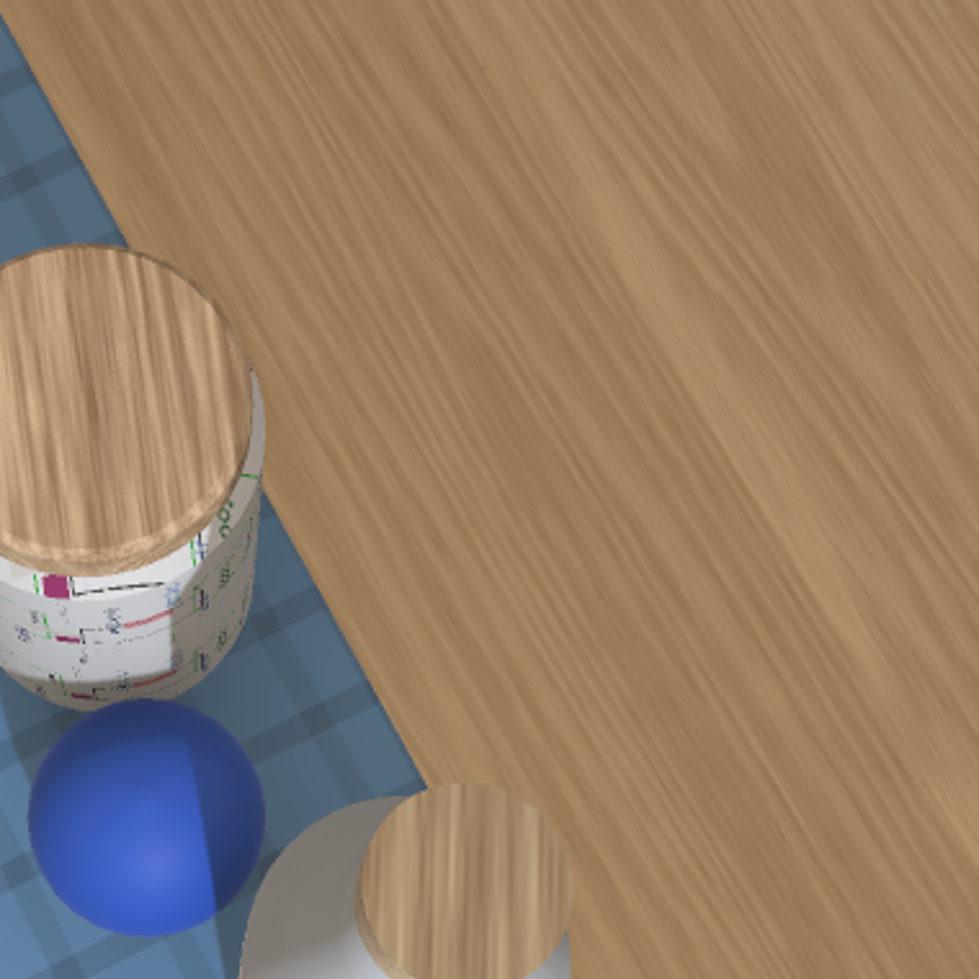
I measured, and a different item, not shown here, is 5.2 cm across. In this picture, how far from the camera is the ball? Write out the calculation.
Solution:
True size ≈ 5.4 cm
Opposite edges: (29, 817), (264, 817)
Size in the image = 264 - 29 = 235 px
Focal length ≈ 2160 px
Depth = focal length · true size / size in the image = 2160 · 5.4 / 235 = 49.6 cm
